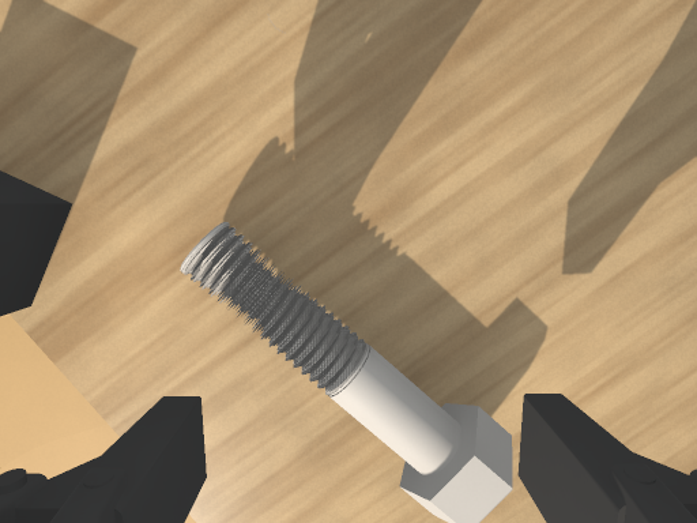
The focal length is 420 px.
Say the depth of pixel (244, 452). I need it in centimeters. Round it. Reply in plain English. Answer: Somewhere near 15 cm.
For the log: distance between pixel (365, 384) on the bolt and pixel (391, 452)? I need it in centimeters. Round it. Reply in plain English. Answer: 5 cm or so.
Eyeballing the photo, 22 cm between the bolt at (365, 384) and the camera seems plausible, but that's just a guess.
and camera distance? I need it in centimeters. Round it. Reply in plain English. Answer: About 12 cm.
